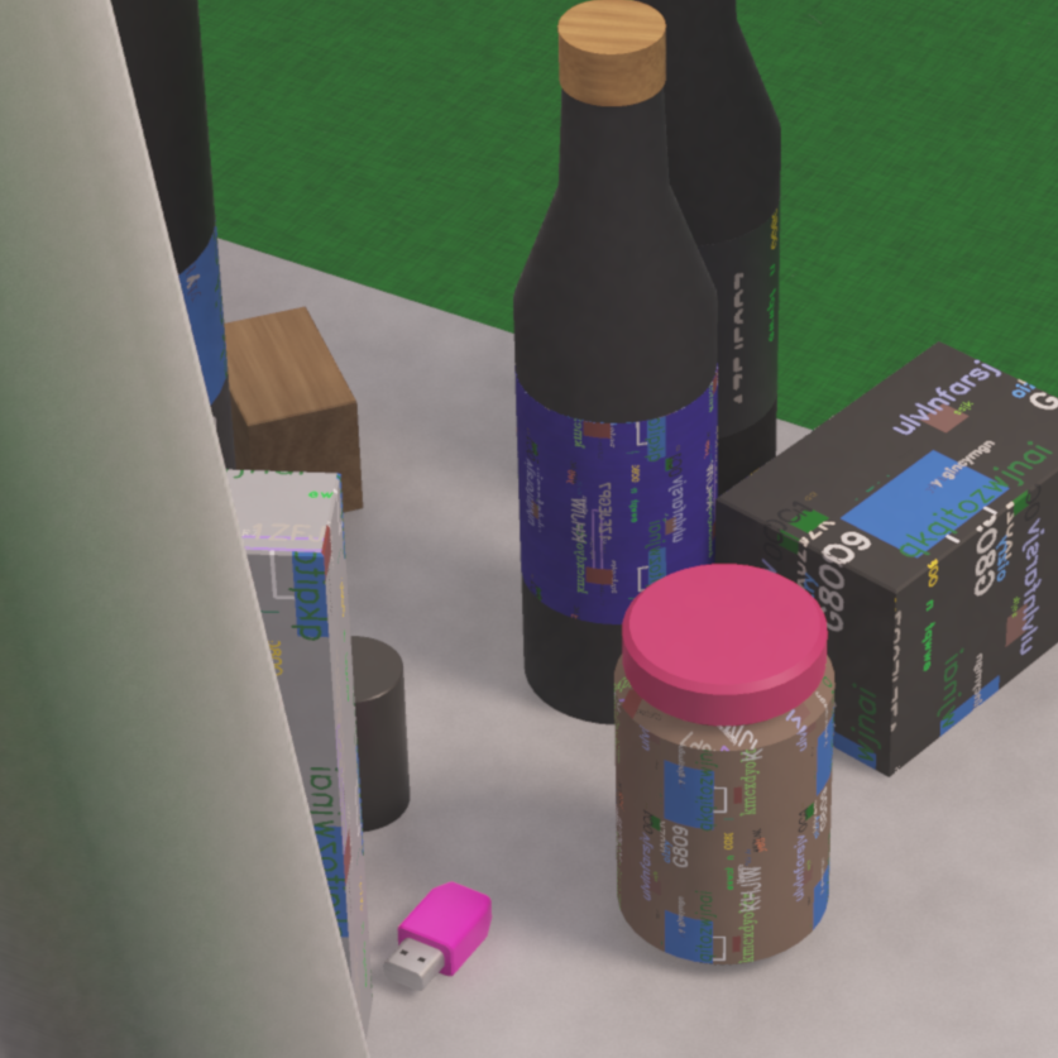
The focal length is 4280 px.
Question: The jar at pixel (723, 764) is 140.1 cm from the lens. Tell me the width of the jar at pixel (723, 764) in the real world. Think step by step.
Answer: Depth ≈ 140.1 cm (your figure)
Endpoints: (616, 764), (832, 764)
Size in the image = 832 − 616 = 216 px
Physical size = depth × size in the image / focal length = 140.1 × 216 / 4280 = 7.1 cm
